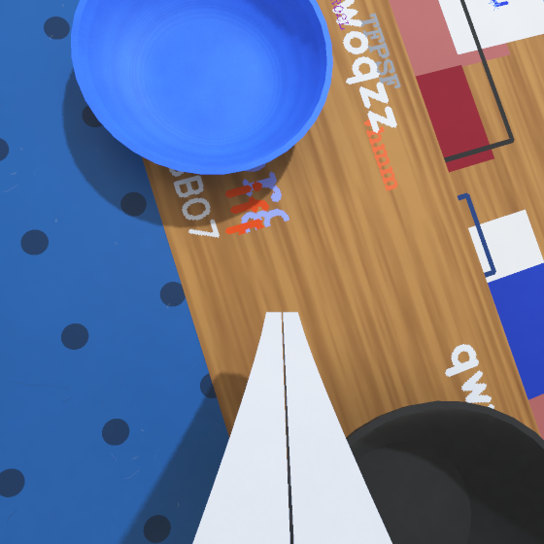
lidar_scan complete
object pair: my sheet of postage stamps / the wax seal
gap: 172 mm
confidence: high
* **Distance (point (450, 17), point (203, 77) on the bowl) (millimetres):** 156
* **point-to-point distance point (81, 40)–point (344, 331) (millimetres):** 189
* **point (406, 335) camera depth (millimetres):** 168
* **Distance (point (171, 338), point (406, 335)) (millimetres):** 127
